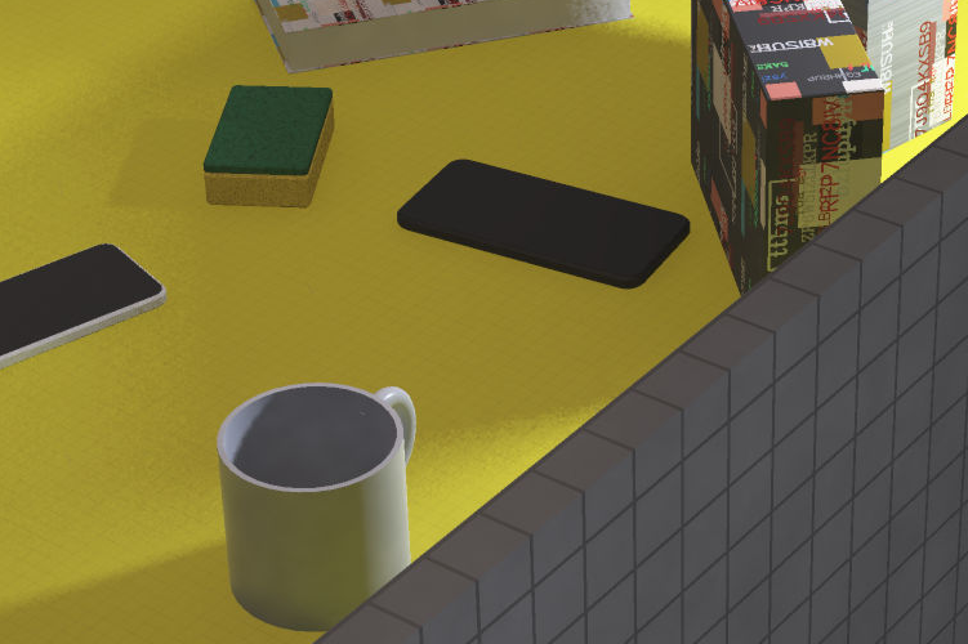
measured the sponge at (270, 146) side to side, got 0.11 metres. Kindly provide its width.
0.11 metres wide.
